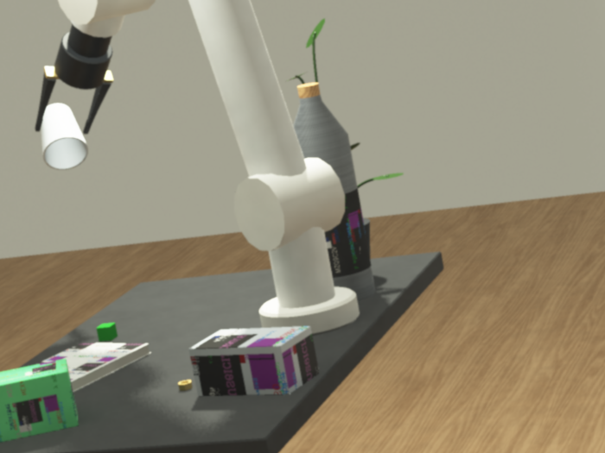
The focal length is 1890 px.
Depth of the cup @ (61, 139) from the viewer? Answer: 9.7 feet
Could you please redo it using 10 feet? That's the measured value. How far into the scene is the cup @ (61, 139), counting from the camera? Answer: 10 feet
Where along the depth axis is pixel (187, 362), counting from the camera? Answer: 8.5 feet
